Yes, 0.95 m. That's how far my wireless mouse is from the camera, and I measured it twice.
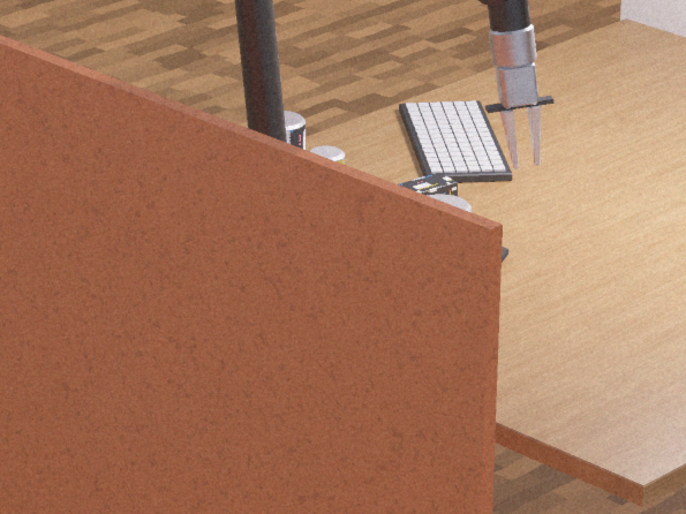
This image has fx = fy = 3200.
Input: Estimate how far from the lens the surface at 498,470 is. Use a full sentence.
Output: The surface at 498,470 has a depth from the camera of 5.33 m.
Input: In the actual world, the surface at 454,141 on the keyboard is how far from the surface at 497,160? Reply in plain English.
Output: Straight-line distance, the surface at 454,141 on the keyboard to the surface at 497,160: 0.1 m.
